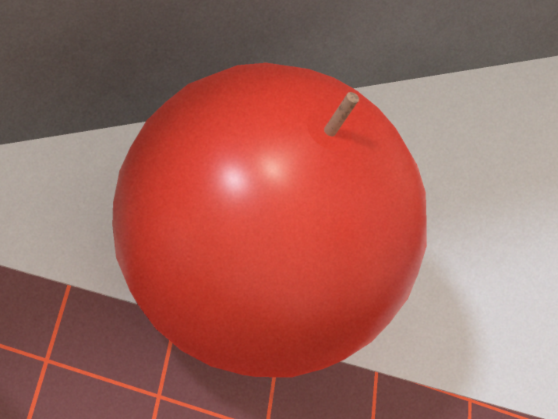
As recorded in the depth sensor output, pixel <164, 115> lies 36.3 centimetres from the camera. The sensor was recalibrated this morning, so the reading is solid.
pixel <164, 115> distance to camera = 36.3 centimetres.
